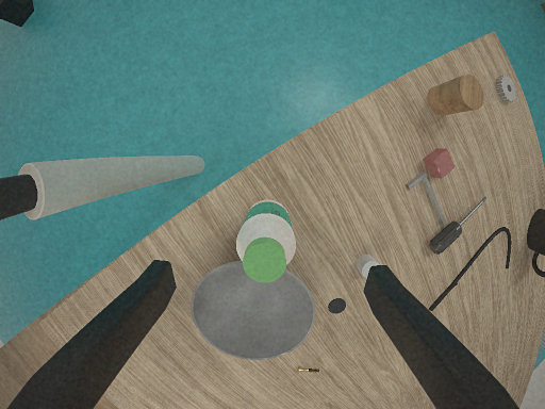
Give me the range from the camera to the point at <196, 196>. 1.211 m
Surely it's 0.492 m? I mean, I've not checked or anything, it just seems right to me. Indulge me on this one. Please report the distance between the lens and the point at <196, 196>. 1.211 m
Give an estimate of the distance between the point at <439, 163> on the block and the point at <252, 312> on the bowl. 0.292 m
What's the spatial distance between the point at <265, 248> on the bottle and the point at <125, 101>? 1.369 m
